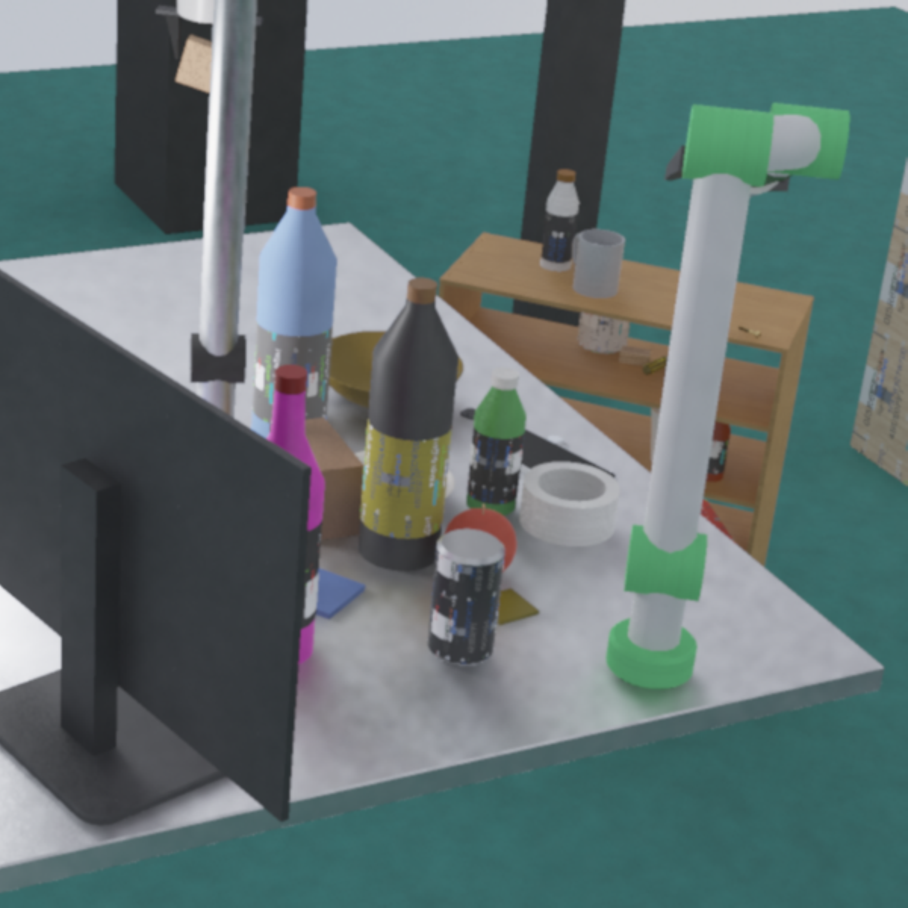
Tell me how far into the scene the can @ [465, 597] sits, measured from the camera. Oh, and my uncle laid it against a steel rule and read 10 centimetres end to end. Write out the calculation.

Actual size ≈ 10.0 cm (given)
Opposite edges: (459, 665), (472, 530)
Size in pixels = √((472 − 459)² + (665 − 530)²) = 136 px
Focal length ≈ 2070 px
Depth = focal length × actual size ÷ size in pixels = 2070 × 10.0 ÷ 136 = 152.2 cm
